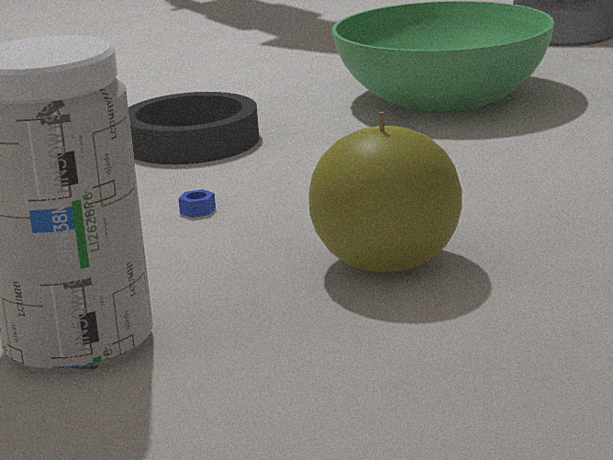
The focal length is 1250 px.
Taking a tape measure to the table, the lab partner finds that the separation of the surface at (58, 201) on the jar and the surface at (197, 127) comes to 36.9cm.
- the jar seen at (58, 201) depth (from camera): 64.8cm.
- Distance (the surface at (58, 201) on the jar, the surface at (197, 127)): 36.9cm.
